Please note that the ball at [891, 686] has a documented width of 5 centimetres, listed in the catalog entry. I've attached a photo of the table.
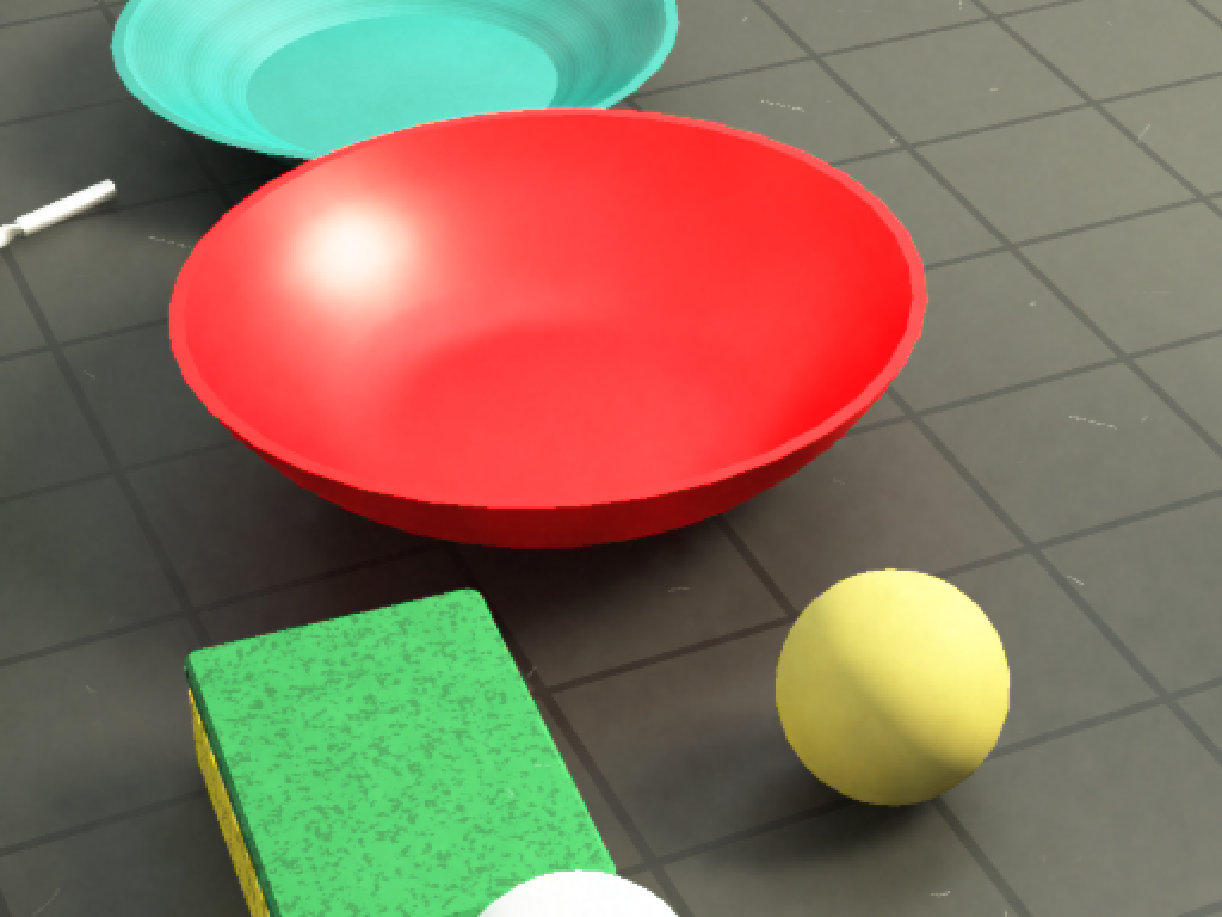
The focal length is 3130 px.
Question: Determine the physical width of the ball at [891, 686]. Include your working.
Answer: Actual span: about 5.0 cm (given)
There's nothing to calculate: the width is 5.0 cm.
